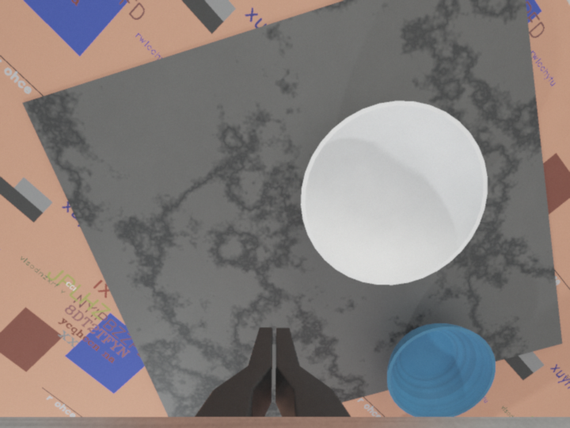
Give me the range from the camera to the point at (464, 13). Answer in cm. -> about 28.4 centimeters
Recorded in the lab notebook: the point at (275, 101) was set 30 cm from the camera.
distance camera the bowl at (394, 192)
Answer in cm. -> about 31.9 centimeters
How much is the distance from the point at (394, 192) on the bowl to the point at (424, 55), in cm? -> about 11.3 centimeters
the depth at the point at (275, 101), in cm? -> 30 centimeters
